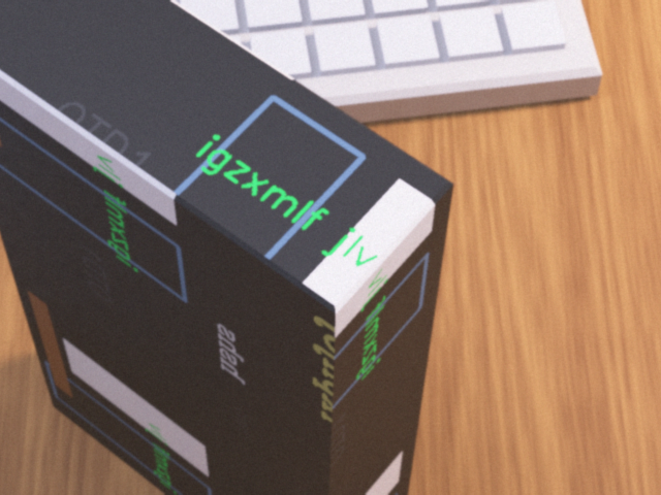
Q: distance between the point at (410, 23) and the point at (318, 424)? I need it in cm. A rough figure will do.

About 20 centimeters.

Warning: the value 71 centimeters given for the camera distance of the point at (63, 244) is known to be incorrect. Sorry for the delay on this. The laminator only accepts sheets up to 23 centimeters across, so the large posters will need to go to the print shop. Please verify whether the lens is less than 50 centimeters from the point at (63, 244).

Yep.

